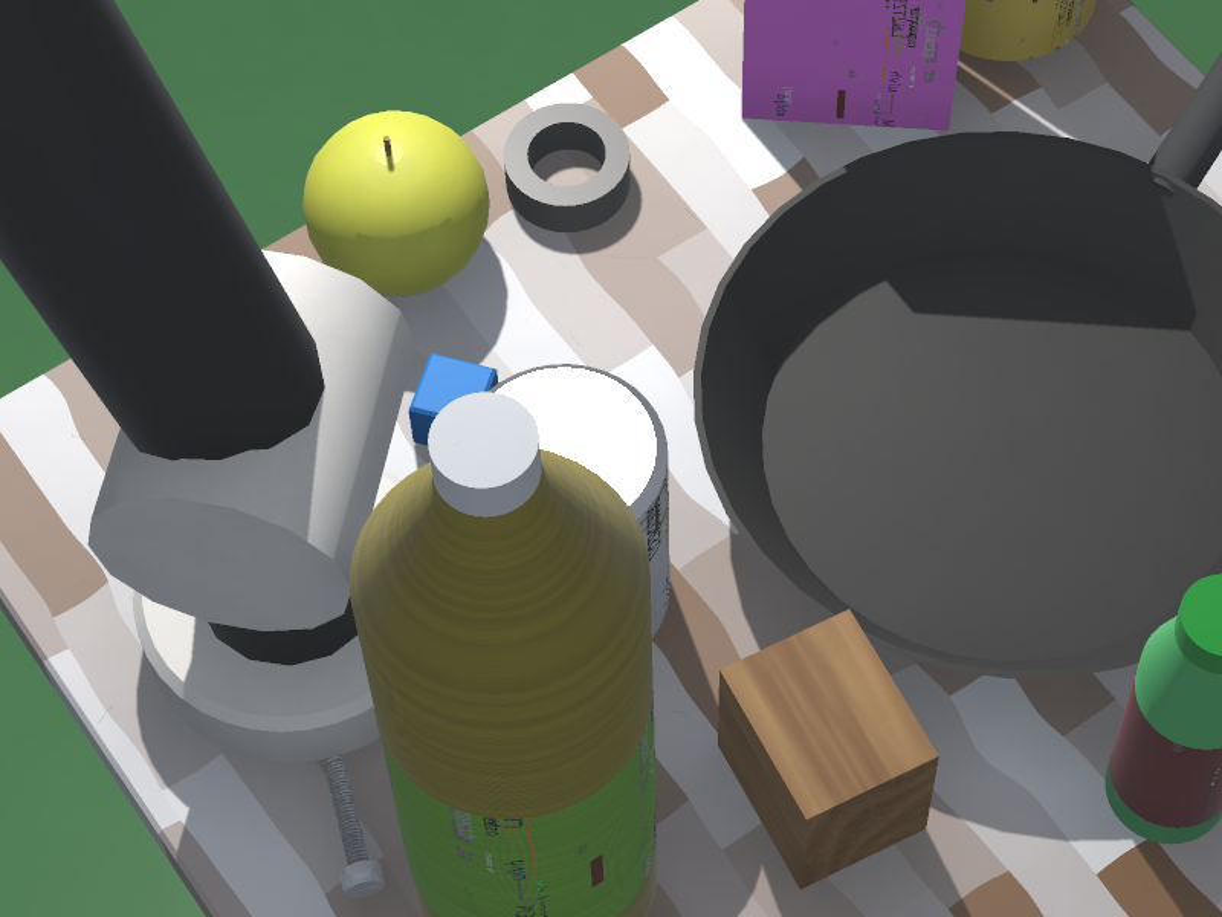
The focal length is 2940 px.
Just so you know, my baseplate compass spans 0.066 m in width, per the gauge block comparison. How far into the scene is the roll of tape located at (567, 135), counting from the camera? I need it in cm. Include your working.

Actual size ≈ 5.1 cm
Edge pixels: (504, 167), (630, 167)
Size in the image = 630 - 504 = 126 px
Depth = focal length * actual size / size in the image = 2940 * 5.1 / 126 = 119.0 cm
